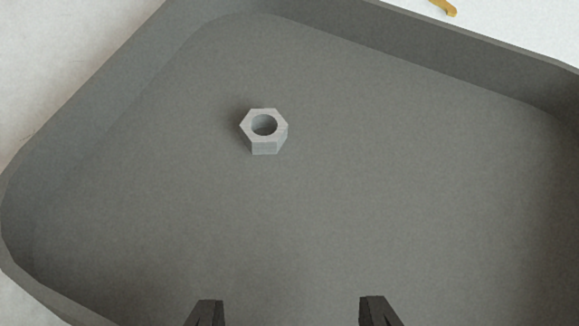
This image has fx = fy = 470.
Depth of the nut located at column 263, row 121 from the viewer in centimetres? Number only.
18.5
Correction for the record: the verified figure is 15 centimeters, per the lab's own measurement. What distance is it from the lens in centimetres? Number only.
15
